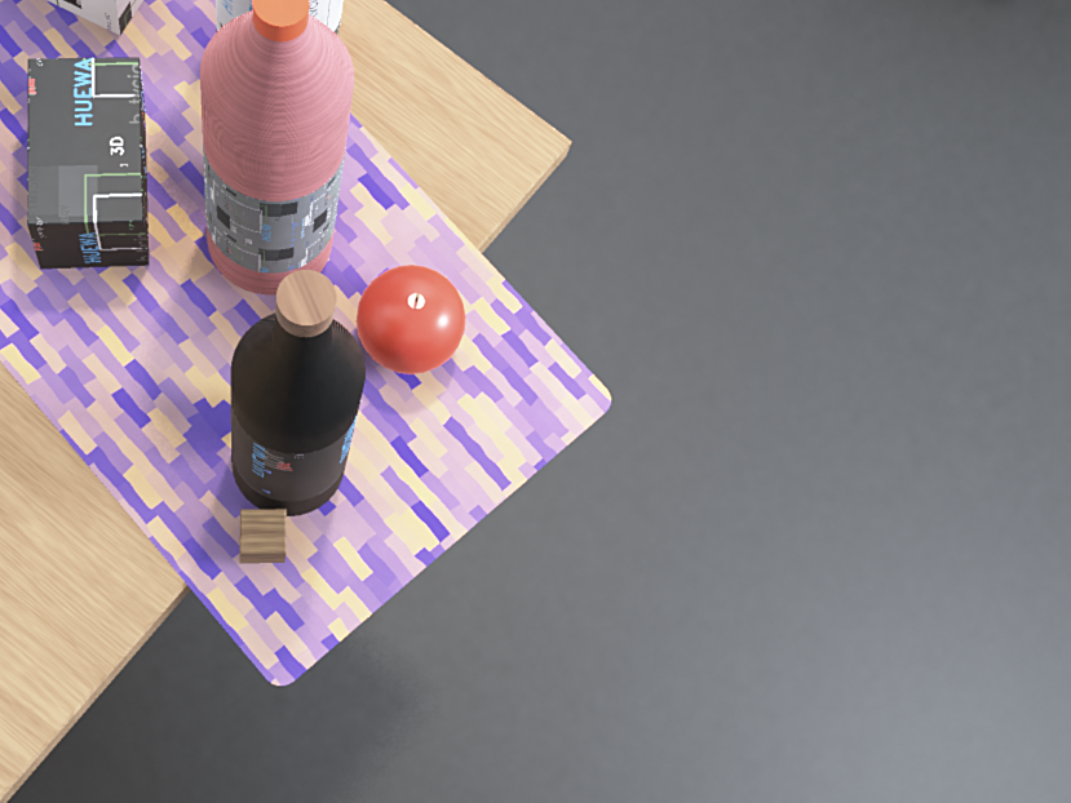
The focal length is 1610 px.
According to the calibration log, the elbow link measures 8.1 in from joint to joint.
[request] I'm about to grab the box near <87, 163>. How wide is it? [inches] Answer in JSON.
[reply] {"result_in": 3}
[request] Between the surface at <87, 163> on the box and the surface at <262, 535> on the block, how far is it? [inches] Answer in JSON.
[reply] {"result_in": 10.6}
